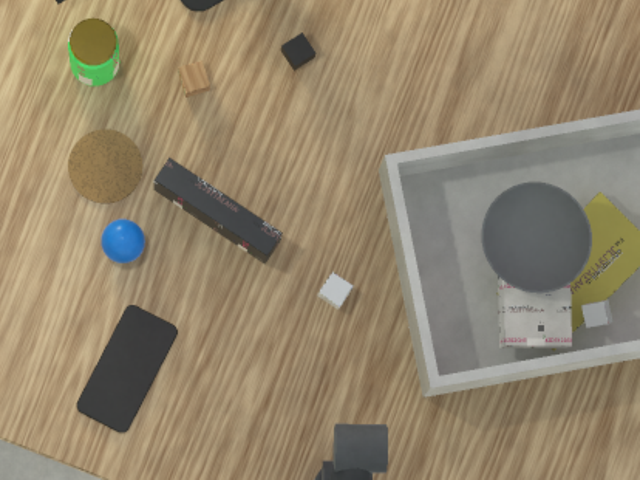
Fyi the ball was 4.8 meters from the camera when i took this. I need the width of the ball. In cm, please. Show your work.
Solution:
Distance from the camera = 480.0 cm (given)
Edges: (107, 256), (137, 227)
Span in pixels = sqrt((137 - 107)^2 + (256 - 227)^2) = 42 px
Focal length ≈ 3340 px
True span = distance from the camera * span in pixels / focal length = 480.0 * 42 / 3340 = 6.0 cm
